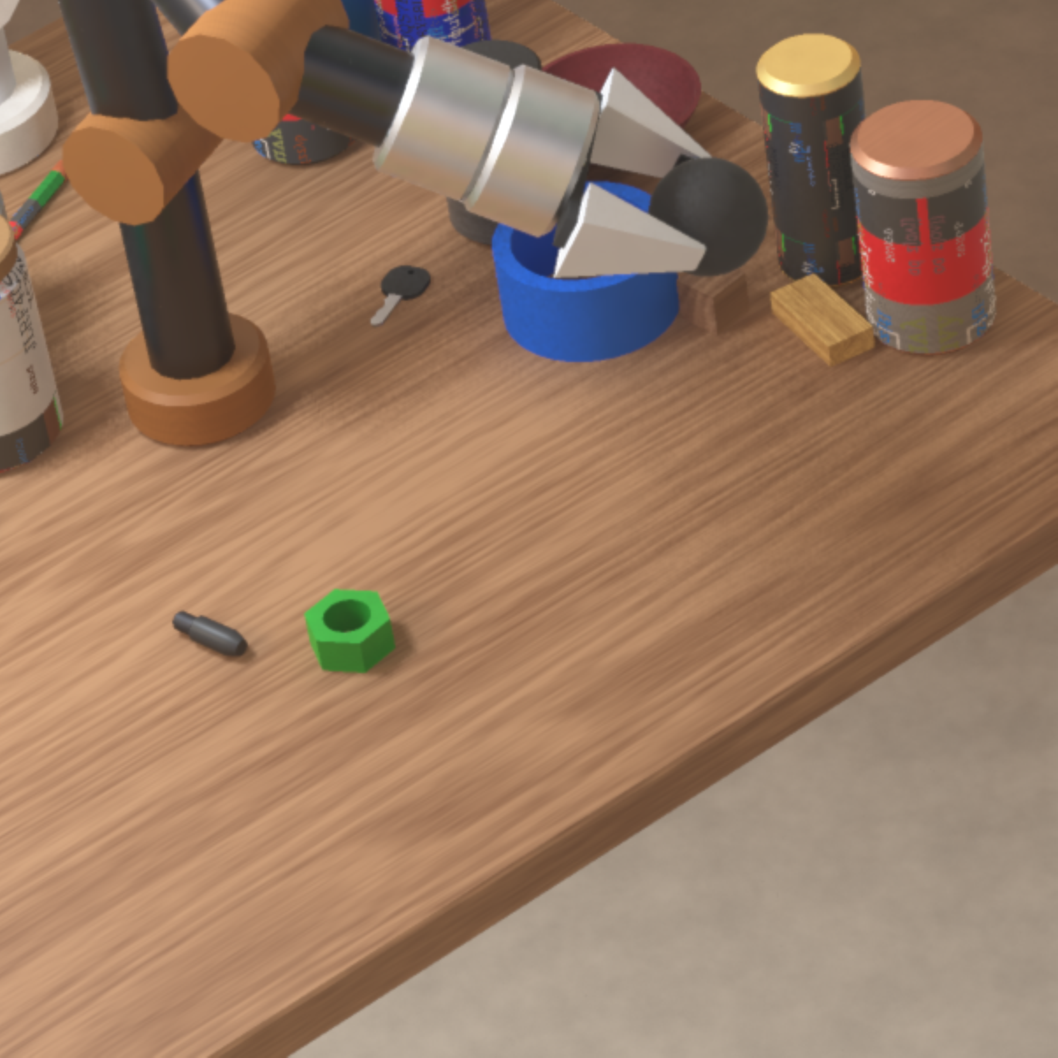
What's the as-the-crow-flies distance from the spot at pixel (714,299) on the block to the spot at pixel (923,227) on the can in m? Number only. 0.13
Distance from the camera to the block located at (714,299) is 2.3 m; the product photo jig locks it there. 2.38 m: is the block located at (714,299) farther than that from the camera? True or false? False
